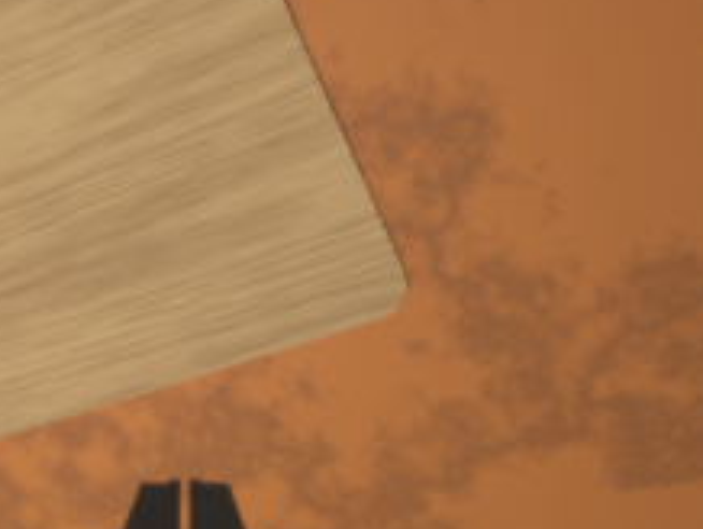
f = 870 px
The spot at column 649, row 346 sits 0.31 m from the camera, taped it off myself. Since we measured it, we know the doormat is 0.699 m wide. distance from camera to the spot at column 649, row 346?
0.31 m

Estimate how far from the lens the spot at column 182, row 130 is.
~0.271 m

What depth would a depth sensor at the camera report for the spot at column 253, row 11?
~0.254 m

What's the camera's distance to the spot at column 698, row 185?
~0.284 m

